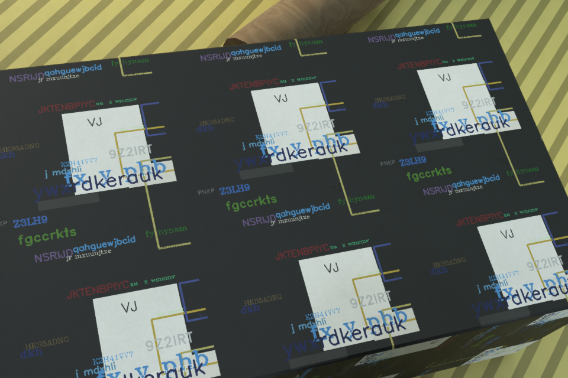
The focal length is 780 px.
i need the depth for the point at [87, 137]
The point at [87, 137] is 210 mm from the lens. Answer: 210 mm.
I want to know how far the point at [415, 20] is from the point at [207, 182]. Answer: 161 mm.
